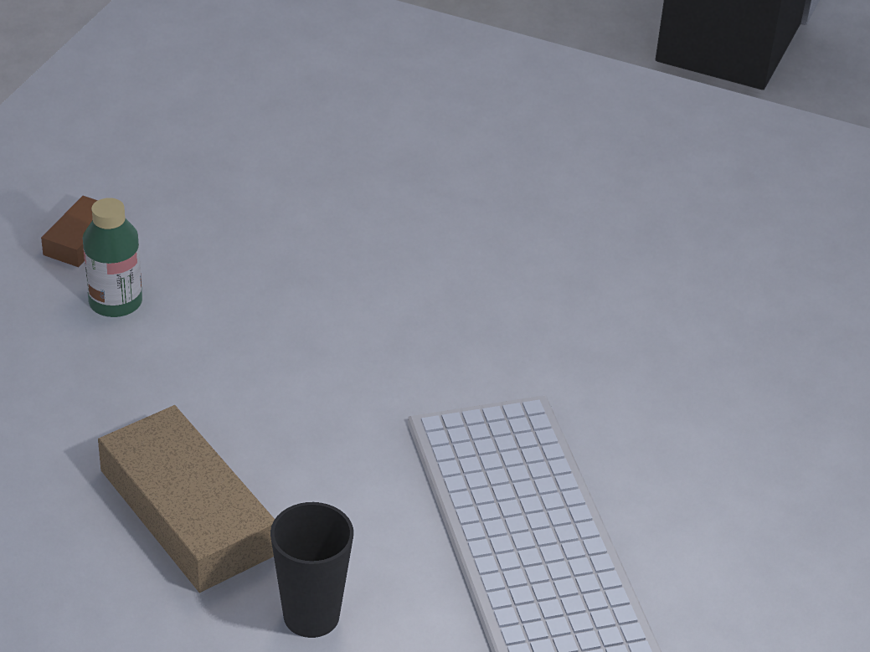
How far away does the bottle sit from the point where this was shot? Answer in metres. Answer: 1.82
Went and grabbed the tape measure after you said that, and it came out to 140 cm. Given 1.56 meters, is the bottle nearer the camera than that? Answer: Yes.
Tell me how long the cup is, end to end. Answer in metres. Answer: 0.09
